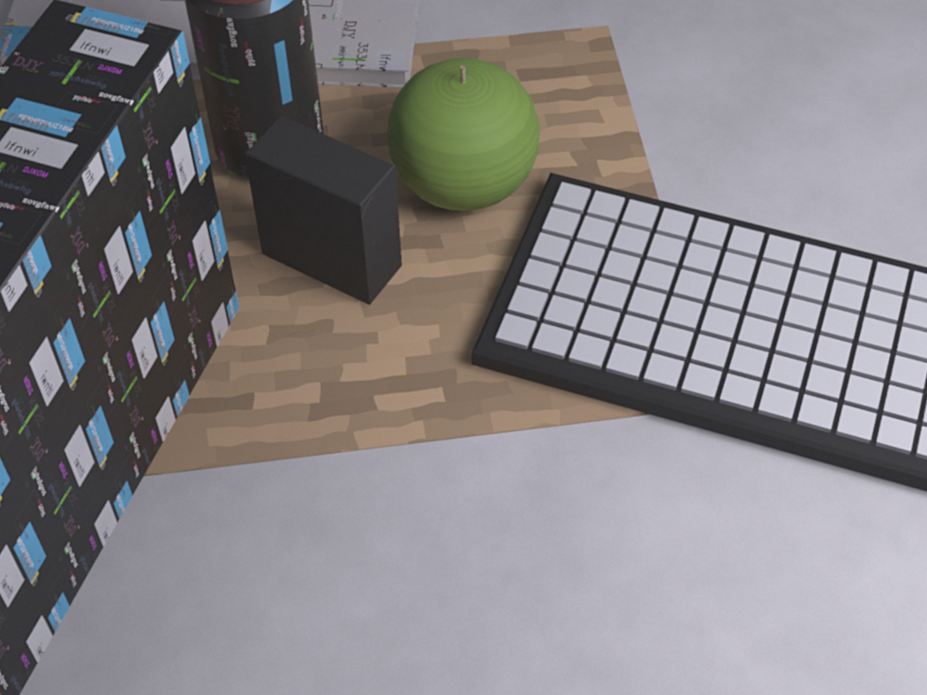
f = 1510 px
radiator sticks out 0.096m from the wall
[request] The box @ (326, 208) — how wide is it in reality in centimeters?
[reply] 8.5 cm
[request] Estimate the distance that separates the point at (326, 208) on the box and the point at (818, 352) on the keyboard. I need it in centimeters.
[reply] 25.2 cm
